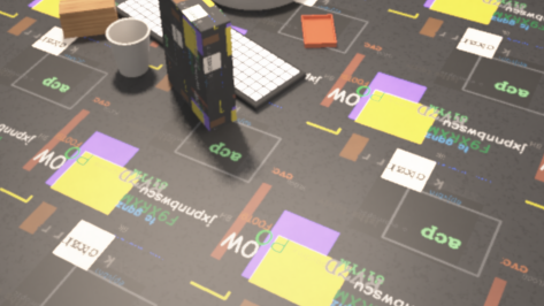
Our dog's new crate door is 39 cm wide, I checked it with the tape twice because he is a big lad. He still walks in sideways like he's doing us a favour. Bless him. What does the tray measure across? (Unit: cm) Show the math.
Distance from the camera ~ 160.5 cm
Edge pixels: (303, 31), (334, 30)
Apparent size = sqrt((334 - 303)**2 + (31 - 30)**2) = 31 px
Focal length ~ 810 px
Actual size = distance from the camera * apparent size / focal length = 160.5 * 31 / 810 = 6.1 cm
